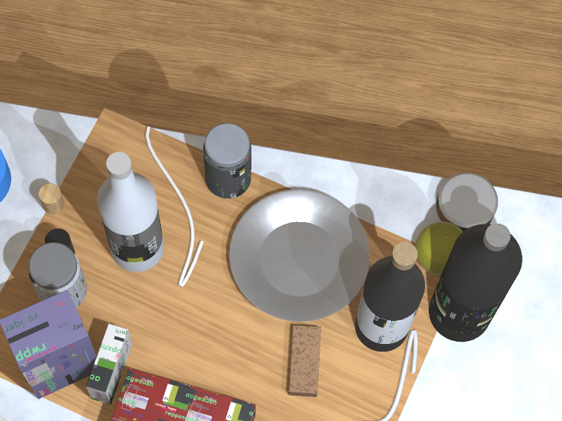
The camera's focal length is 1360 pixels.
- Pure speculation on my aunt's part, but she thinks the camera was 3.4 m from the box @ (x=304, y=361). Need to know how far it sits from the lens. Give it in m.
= 1.86
